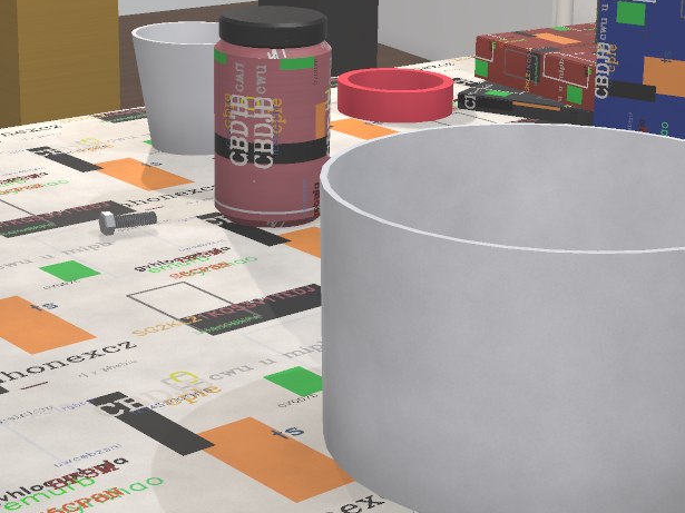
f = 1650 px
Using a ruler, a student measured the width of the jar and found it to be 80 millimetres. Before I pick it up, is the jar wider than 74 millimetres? Yes.
